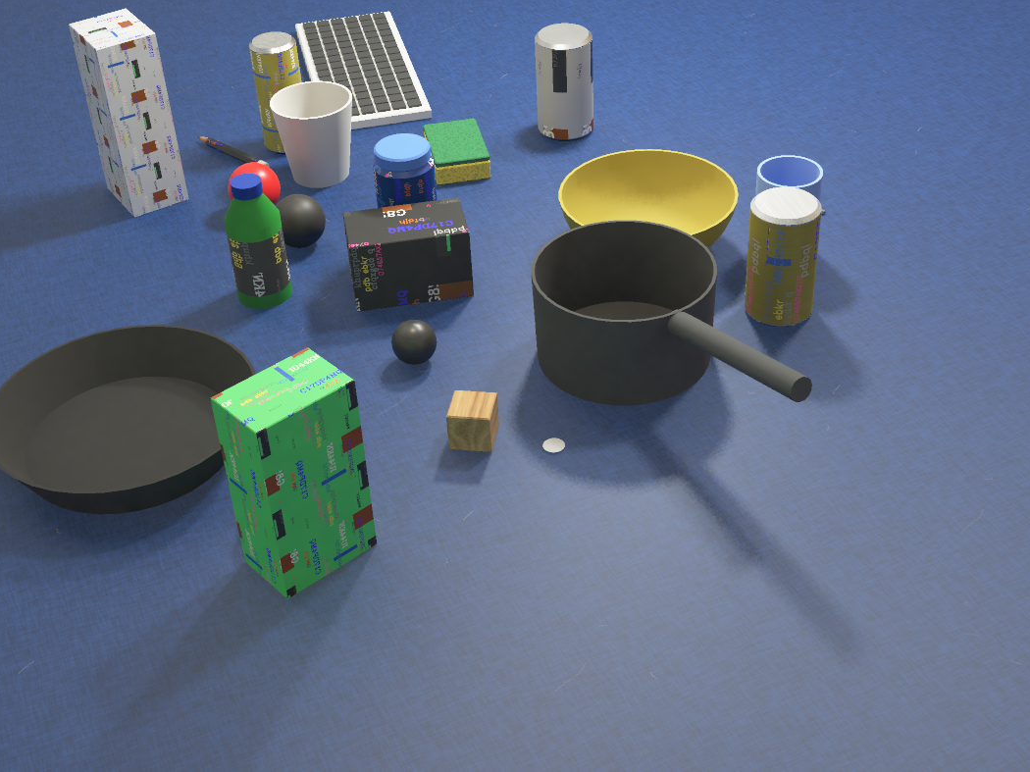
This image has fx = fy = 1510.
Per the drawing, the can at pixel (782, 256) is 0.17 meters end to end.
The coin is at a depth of 1.7 meters.
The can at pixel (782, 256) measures 0.08 meters across.
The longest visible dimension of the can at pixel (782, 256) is 0.17 meters.
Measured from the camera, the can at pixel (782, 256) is 1.8 meters away.
